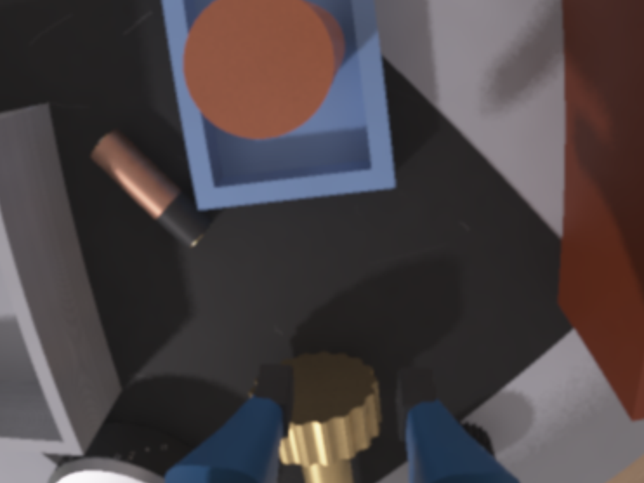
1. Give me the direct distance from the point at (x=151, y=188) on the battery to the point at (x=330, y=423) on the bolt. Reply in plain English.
The segment joining the point at (x=151, y=188) on the battery and the point at (x=330, y=423) on the bolt has a length of 10 centimeters.
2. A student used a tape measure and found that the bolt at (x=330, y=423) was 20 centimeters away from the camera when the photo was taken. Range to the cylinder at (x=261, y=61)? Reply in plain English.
The depth at the cylinder at (x=261, y=61) is 12 centimeters.
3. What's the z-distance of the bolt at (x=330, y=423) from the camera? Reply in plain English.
Measured from the camera, the bolt at (x=330, y=423) is 20 centimeters away.
